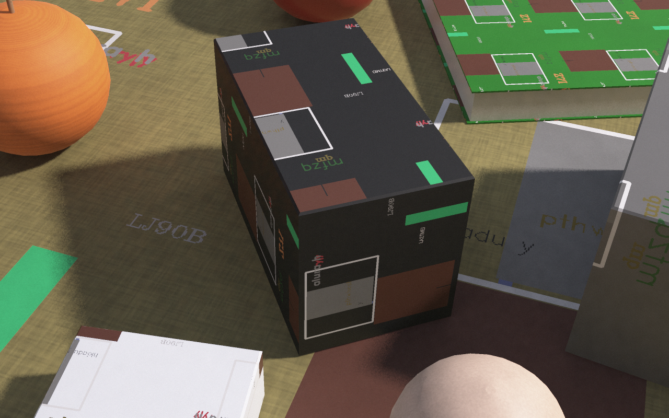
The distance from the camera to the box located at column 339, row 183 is 284 mm.
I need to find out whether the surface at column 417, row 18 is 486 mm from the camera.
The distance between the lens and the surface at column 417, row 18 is 526 mm.
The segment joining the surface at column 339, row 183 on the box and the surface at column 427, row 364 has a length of 83 mm.
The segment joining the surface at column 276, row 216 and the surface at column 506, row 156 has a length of 159 mm.
